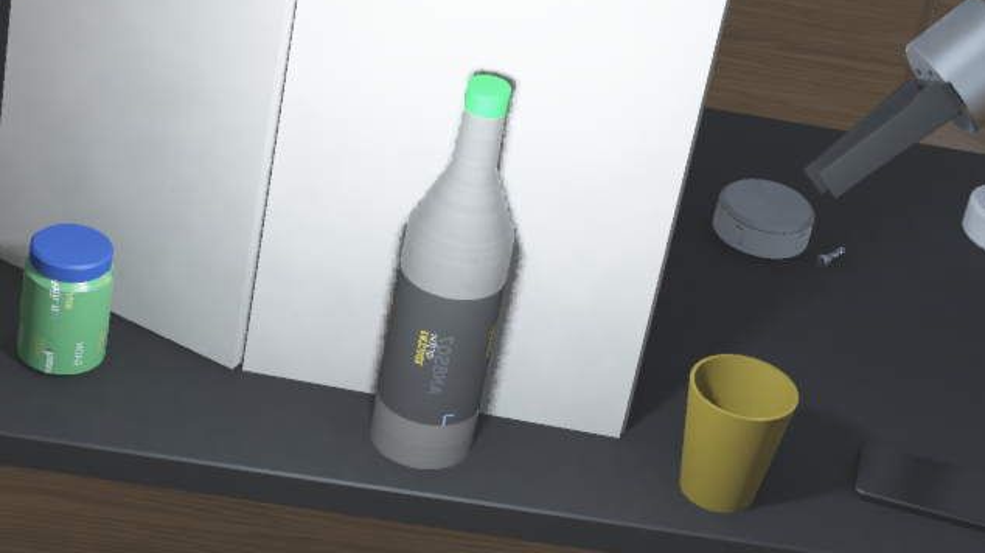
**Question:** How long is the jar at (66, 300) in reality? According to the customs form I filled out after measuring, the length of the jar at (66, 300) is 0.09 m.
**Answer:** 0.09 m

